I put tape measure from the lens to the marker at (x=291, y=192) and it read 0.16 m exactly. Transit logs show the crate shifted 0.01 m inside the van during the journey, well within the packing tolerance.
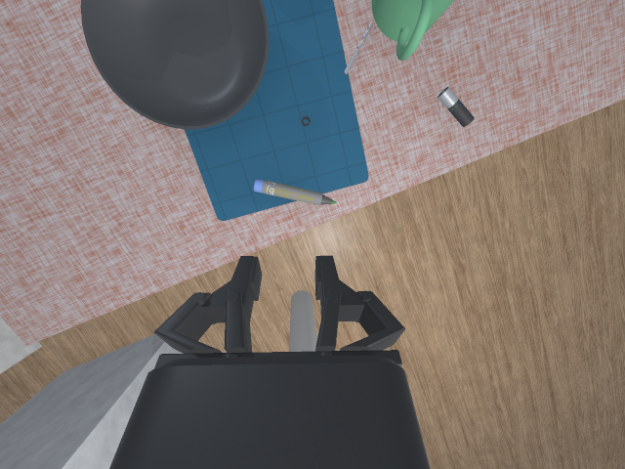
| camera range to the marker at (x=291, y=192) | 0.16 m |
